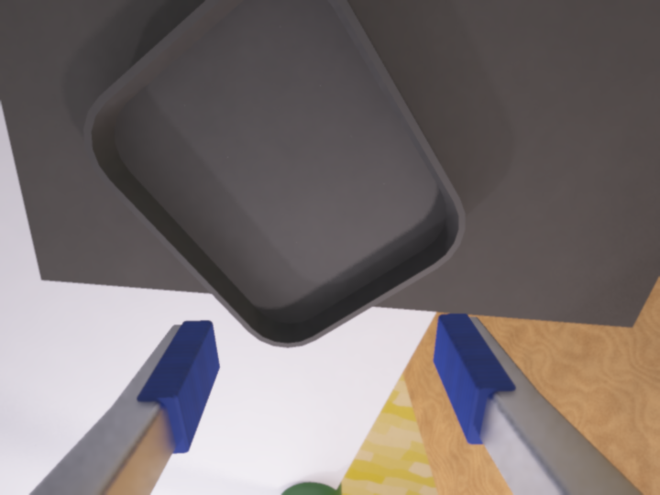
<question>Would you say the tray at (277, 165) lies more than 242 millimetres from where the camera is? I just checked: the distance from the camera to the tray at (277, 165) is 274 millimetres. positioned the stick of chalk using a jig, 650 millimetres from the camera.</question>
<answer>yes</answer>
